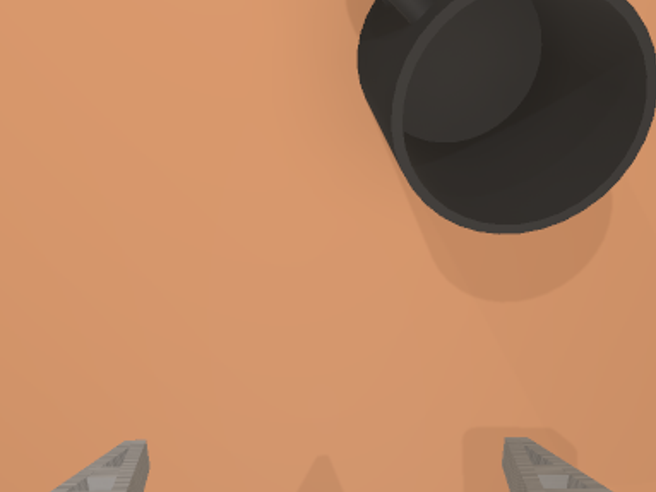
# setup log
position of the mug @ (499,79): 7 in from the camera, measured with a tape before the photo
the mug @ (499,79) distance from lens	7 in
